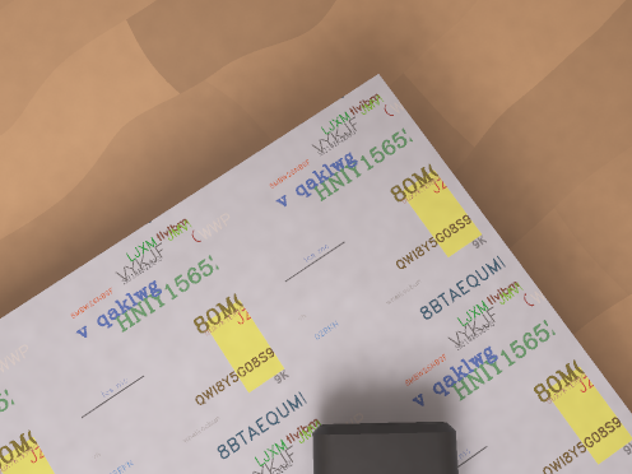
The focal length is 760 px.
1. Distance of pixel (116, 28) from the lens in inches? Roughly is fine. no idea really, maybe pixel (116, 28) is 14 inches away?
Approx. 10 inches.
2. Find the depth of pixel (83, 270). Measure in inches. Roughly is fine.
Approx. 8 inches.
